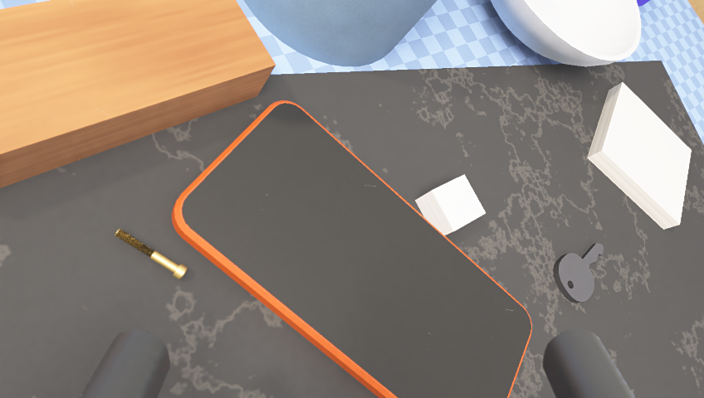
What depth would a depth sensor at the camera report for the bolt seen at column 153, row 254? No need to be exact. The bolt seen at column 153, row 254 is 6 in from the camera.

6 in.

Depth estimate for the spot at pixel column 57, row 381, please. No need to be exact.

5 in.

